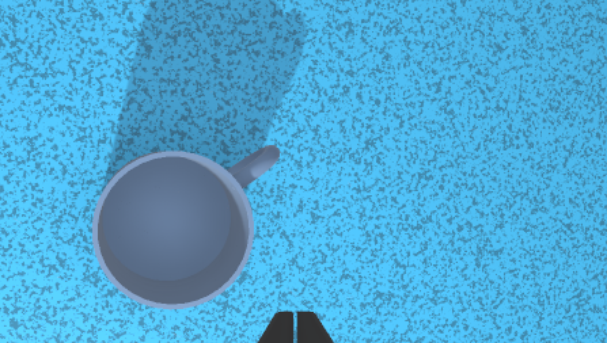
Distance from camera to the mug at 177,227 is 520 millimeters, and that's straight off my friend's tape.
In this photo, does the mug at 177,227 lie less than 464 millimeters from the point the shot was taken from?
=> No.
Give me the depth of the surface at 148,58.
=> About 516 millimeters.
